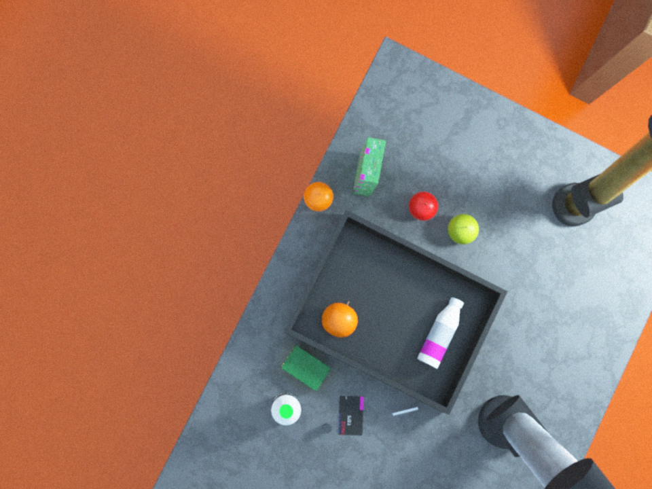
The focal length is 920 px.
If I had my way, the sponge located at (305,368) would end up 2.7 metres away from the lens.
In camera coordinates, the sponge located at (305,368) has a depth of 2.04 metres.
